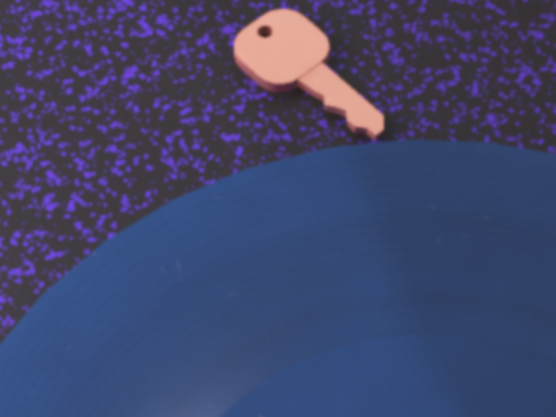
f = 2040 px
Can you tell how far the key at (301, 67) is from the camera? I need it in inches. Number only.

19.7

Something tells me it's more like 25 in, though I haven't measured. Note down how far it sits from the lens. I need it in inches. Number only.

19.7

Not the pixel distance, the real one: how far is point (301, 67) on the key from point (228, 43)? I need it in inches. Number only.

0.8

